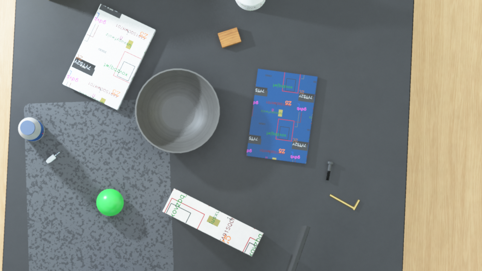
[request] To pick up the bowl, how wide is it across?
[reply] 0.6 ft
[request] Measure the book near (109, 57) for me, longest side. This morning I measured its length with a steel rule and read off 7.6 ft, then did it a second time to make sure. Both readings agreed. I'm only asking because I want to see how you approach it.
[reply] It looks closer to 0.6 ft, so I'd double-check that 7.6 ft.
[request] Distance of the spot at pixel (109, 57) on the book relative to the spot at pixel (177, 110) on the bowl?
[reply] 0.6 ft
